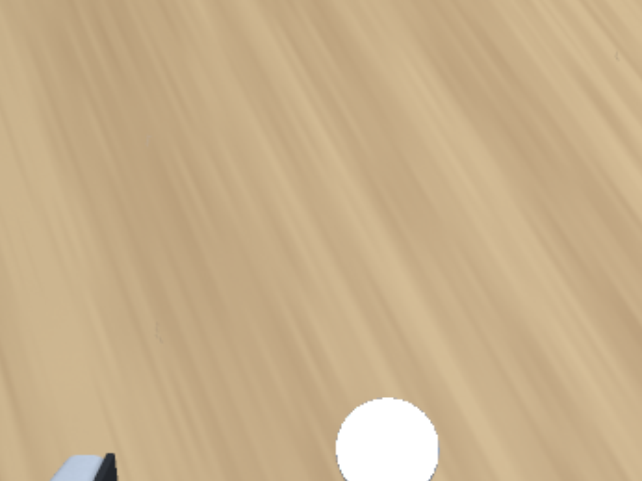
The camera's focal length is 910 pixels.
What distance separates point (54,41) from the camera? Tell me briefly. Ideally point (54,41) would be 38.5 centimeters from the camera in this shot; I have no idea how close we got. Point (54,41) is at a depth of 21.7 centimeters.
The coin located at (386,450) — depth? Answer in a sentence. In camera coordinates, the coin located at (386,450) has a depth of 16.5 centimeters.
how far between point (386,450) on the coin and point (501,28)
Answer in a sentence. In the real scene, point (386,450) on the coin and point (501,28) are separated by 10.1 centimeters, point to point.
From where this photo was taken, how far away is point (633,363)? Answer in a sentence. Seen from the camera, point (633,363) lies at a depth of 17 centimeters.
